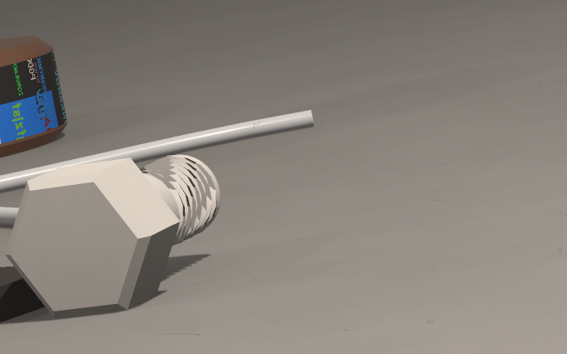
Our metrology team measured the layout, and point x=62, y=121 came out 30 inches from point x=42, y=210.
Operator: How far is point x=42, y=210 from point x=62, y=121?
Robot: 30 inches.
